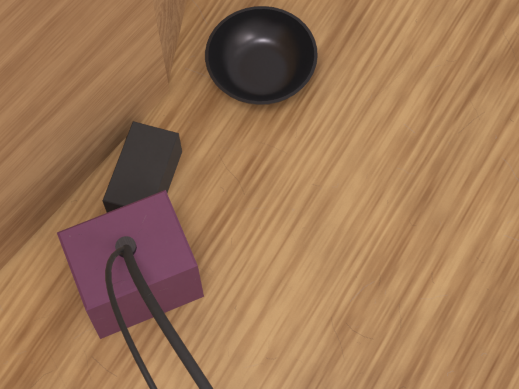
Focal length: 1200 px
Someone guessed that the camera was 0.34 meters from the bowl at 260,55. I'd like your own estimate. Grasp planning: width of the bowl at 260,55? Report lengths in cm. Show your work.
Depth ≈ 107.5 cm
Opposite edges: (205, 55), (317, 55)
Size in pixels = 317 - 205 = 112 px
Real size = depth × size in pixels / focal length = 107.5 × 112 / 1200 = 10.0 cm
